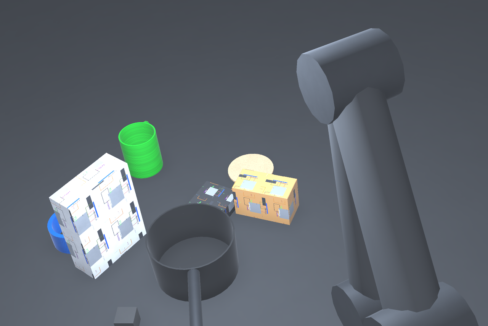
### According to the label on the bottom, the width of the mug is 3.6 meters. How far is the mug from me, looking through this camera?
1.63 meters

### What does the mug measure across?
That 3.6 meters doesn't fit this picture. I'd estimate 0.08 meters.

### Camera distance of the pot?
1.49 meters

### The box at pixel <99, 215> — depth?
1.4 meters

